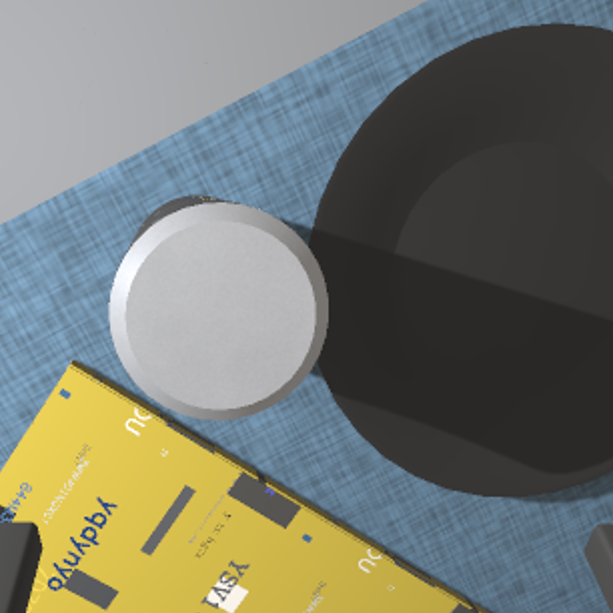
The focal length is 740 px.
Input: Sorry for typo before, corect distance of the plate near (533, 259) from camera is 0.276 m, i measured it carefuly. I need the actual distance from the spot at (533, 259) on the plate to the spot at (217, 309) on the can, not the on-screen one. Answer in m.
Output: Straight line: 0.165 m.
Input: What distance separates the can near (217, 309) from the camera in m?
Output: That's 0.146 m.
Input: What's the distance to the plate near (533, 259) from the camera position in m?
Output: 0.276 m.
